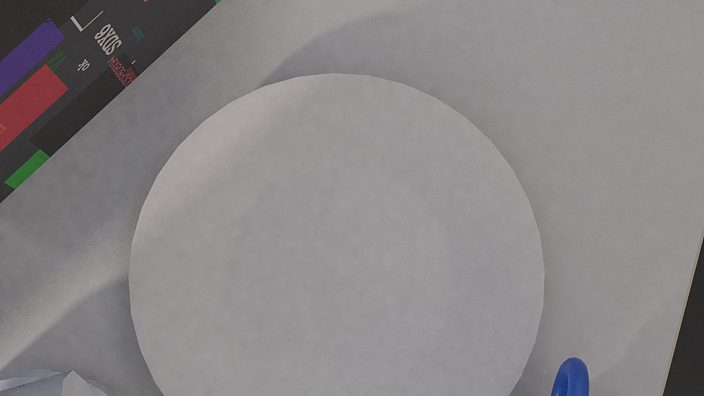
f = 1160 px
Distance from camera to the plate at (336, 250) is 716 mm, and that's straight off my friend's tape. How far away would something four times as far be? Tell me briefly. That would be 2864 mm.
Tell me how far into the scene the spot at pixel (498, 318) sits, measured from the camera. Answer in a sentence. The z-distance from the camera to the spot at pixel (498, 318) is 697 mm.
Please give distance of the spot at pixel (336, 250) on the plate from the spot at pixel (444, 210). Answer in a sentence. The direct distance between the spot at pixel (336, 250) on the plate and the spot at pixel (444, 210) works out to 72 mm.
